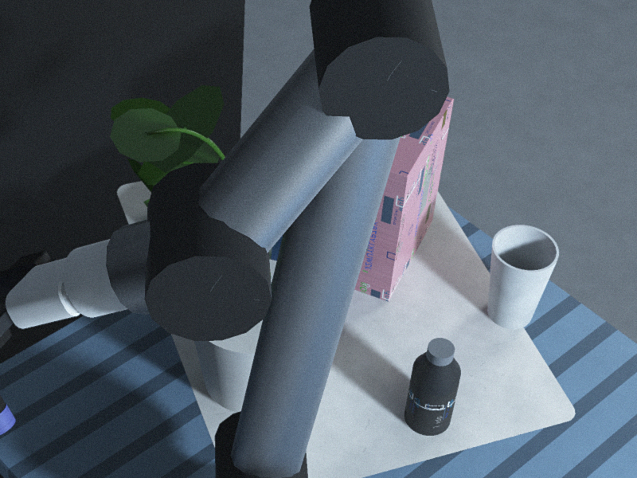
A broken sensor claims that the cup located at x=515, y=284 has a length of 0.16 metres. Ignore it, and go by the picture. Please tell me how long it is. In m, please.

0.13

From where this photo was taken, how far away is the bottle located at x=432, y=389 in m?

1.47

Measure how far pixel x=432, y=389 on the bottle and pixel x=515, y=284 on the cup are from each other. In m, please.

0.2

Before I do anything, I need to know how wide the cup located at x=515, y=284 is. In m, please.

0.07

